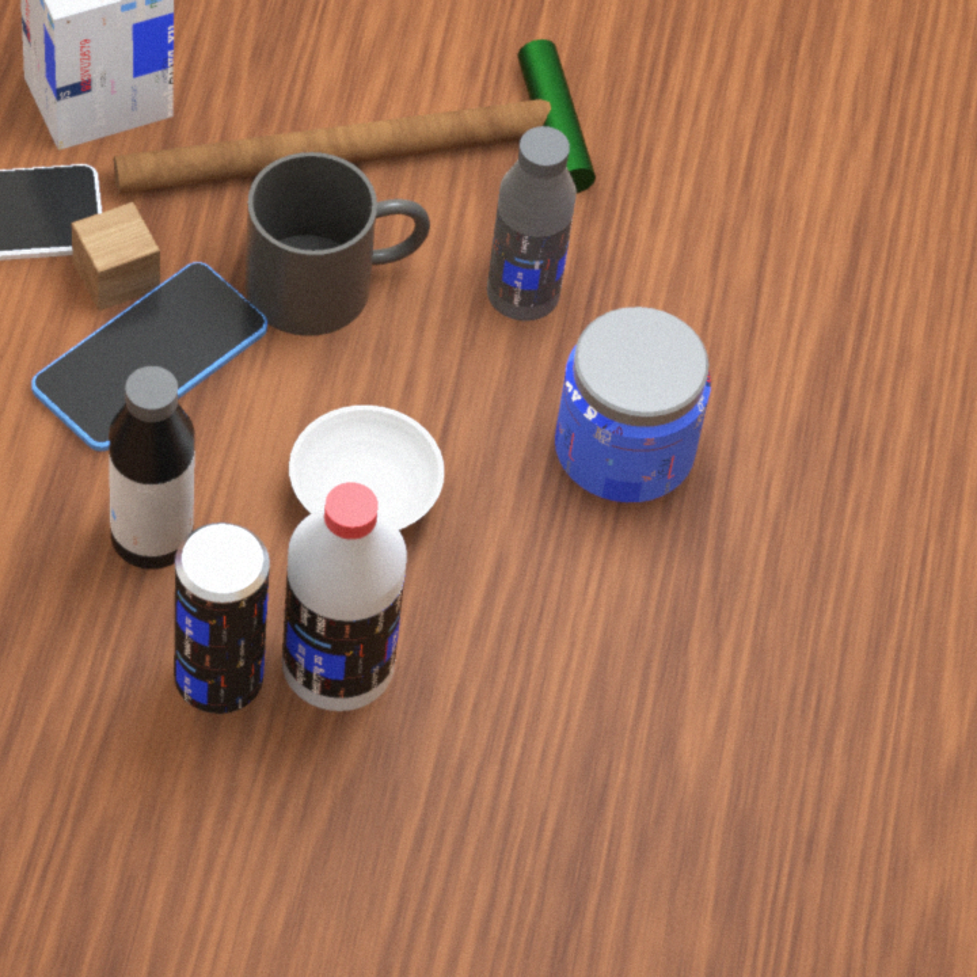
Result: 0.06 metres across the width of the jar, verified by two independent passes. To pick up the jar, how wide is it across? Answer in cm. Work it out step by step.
Real size ≈ 6.0 cm, as given
No estimate is needed, so the answer is 6.0 cm.
